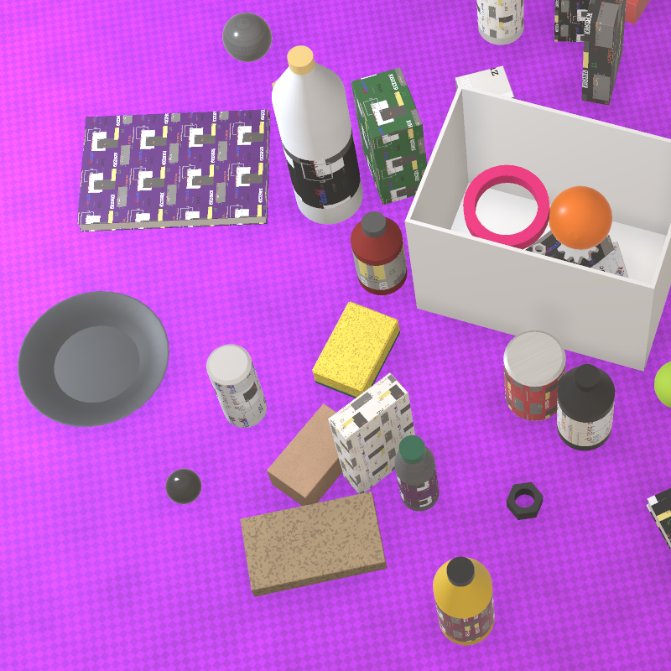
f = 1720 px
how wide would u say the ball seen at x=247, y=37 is roughly 0.06 metres
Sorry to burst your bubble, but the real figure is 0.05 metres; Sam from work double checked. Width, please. 0.05 metres
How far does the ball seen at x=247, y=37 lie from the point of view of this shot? roughly 1.78 metres
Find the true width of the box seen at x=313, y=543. roughly 0.07 metres
